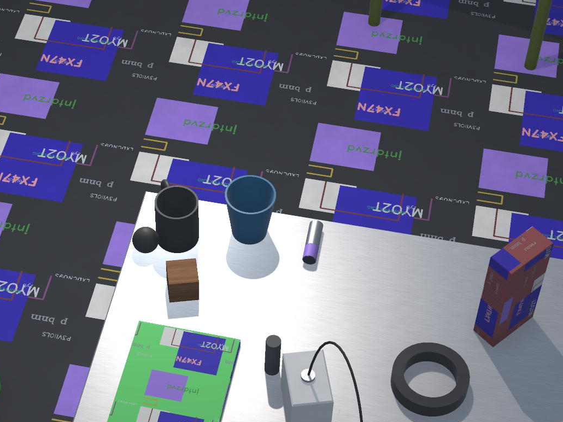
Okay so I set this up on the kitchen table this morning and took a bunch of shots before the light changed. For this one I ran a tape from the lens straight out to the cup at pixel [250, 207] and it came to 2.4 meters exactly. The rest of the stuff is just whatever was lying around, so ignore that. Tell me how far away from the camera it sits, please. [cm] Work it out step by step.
Depth = 240.0 cm (your figure)
So the depth is 240.0 cm.
